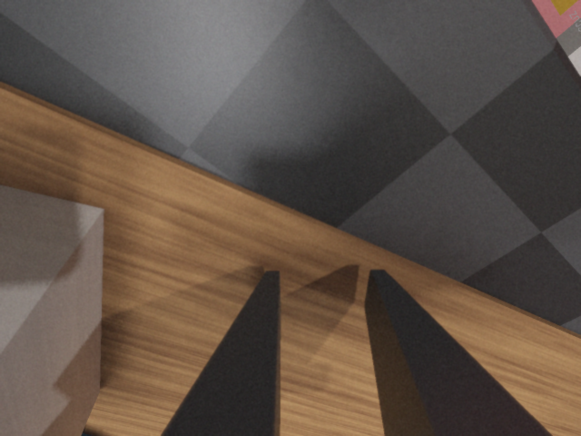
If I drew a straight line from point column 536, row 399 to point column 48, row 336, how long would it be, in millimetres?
approximately 181 millimetres
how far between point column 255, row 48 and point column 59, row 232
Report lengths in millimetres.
approximately 62 millimetres
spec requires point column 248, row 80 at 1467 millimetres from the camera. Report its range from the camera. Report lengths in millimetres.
approximately 83 millimetres
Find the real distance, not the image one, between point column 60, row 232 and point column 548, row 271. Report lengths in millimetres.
approximately 139 millimetres
